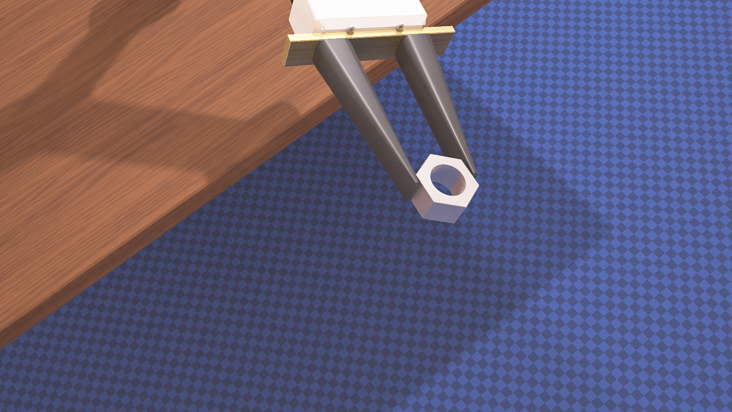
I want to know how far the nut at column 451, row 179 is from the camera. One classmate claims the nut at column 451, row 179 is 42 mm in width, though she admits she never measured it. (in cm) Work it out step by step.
True span ≈ 3.1 cm
Edges: (419, 184), (473, 194)
Span in pixels = √((473 − 419)² + (194 − 184)²) = 55 px
Focal length ≈ 660 px
Depth = focal length × true span / span in pixels = 660 × 3.1 / 55 = 37.2 cm
